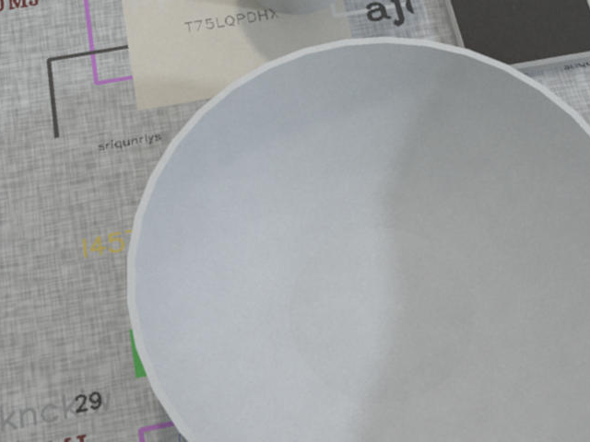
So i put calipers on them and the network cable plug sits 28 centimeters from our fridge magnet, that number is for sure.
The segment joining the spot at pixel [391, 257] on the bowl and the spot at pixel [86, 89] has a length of 16.8 centimeters.
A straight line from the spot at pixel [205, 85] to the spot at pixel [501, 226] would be 15.7 centimeters long.
